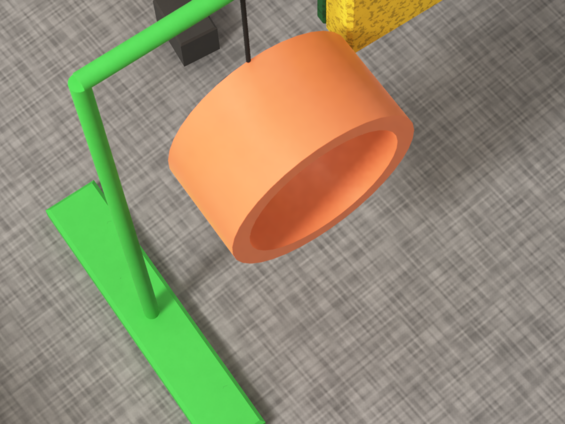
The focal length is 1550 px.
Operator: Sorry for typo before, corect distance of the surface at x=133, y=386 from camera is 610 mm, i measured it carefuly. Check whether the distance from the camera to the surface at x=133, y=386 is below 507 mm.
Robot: nope
